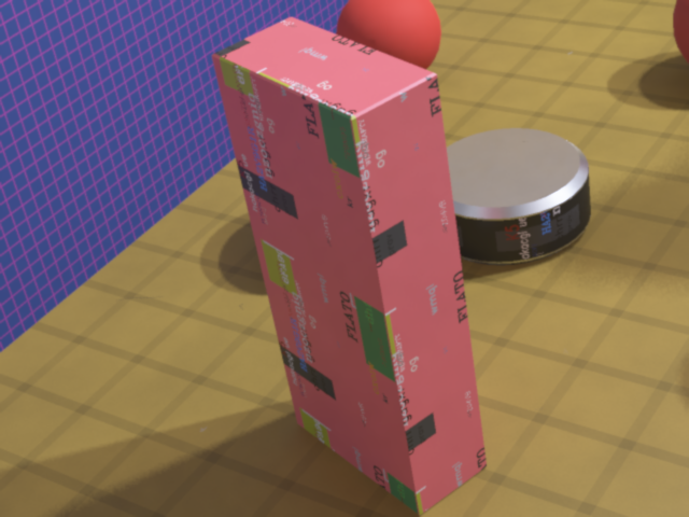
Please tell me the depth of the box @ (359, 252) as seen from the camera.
18.1 in
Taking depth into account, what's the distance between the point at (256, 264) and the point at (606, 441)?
9 in
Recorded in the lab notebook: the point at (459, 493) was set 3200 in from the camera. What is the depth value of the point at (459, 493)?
That 3200 in doesn't fit this picture. I'd estimate 21 in.
